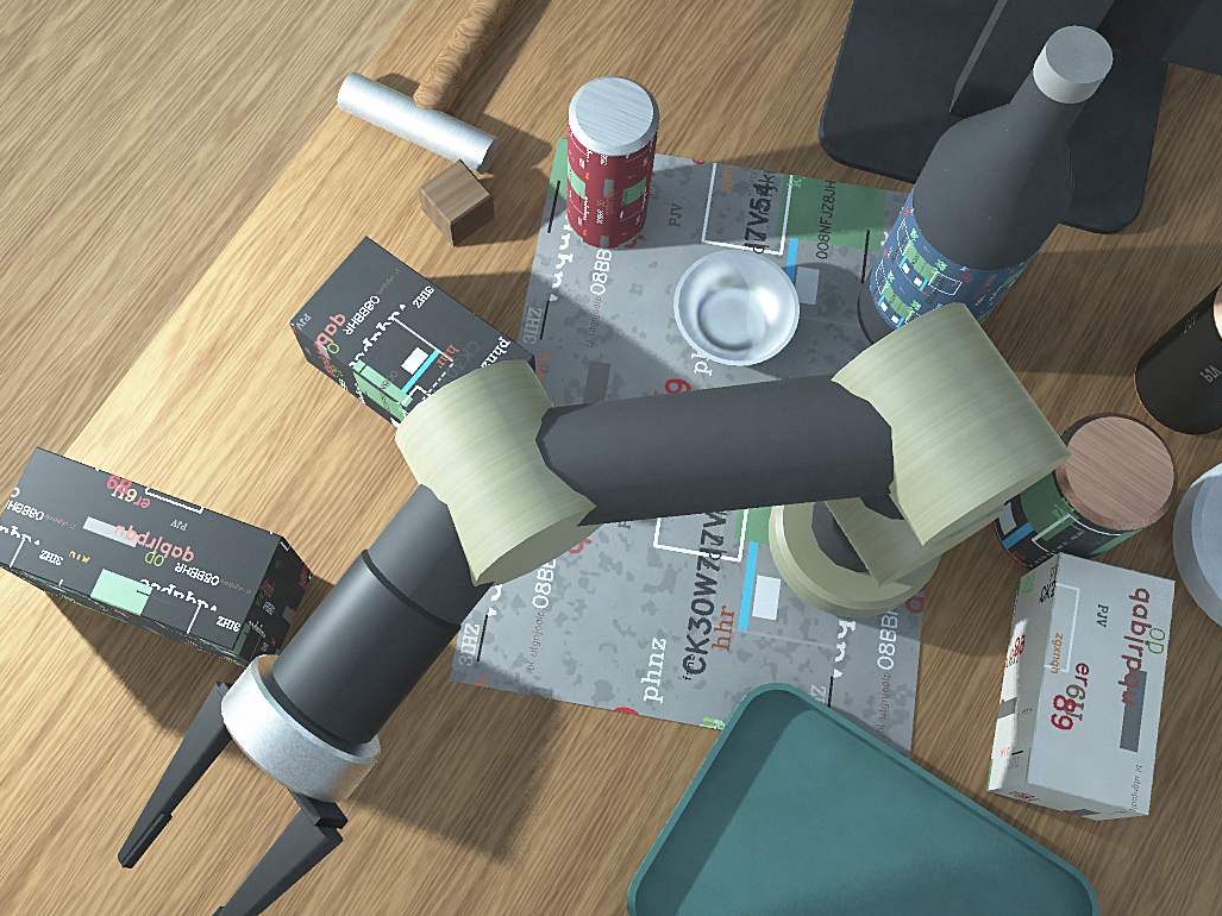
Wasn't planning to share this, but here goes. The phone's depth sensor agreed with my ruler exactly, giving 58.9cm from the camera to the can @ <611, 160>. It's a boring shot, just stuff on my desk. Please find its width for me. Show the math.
Distance = 58.9 cm (as stated)
Edges: (568, 161), (653, 163)
Apparent size = √((653 − 568)² + (163 − 161)²) = 85 px
Focal length ≈ 1390 px
Actual size = distance × apparent size / focal length = 58.9 × 85 / 1390 = 3.6 cm
